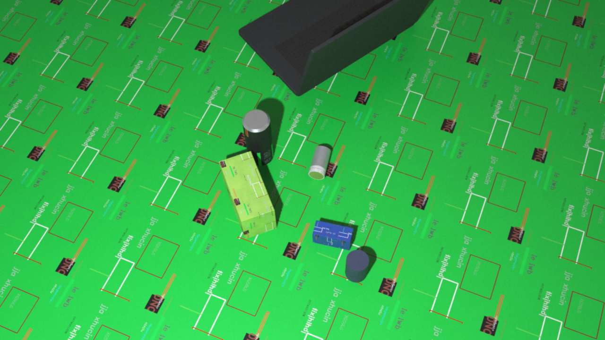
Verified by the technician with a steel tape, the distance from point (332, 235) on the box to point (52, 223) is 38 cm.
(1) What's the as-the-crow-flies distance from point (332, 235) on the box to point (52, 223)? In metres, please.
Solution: 0.38 metres
